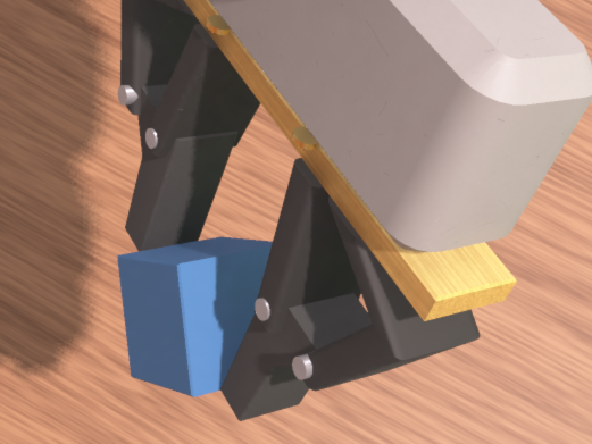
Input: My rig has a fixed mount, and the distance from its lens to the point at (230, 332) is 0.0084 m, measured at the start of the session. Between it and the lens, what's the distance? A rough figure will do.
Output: I think there's been a mix-up: it looks like 0.25 m, not 0.0084 m.
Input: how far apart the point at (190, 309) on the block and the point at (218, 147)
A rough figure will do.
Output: 0.04 m
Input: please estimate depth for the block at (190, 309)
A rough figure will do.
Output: 0.25 m
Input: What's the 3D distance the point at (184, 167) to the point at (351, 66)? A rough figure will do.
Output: 0.08 m
